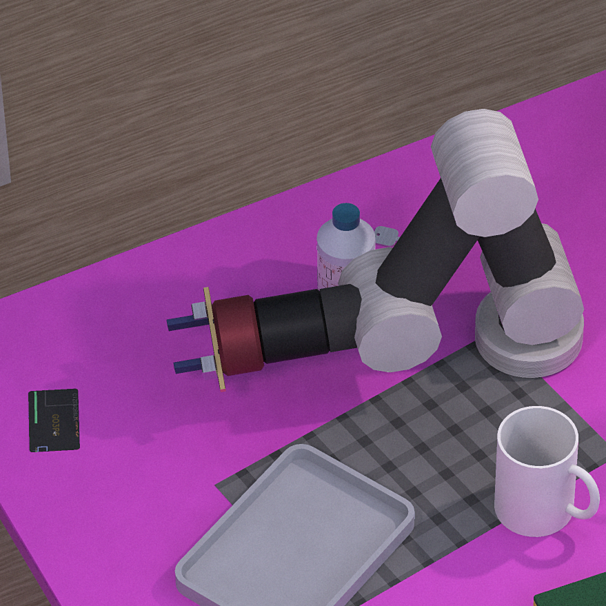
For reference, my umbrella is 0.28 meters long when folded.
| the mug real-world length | 0.14 meters |
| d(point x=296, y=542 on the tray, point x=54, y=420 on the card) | 0.31 meters |
